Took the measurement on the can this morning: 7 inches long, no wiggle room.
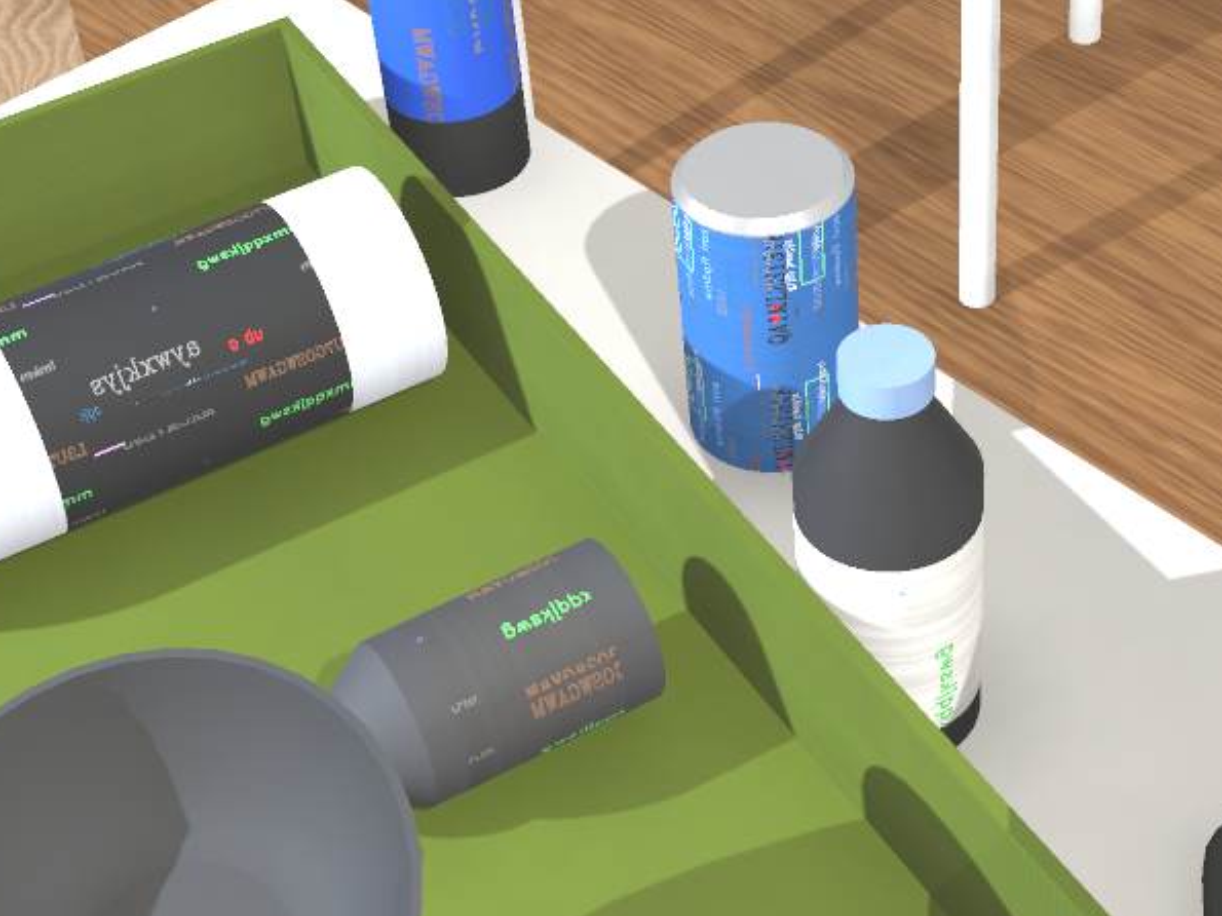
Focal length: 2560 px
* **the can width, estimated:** 3 inches
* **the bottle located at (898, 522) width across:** 3 inches
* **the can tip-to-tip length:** 7 inches
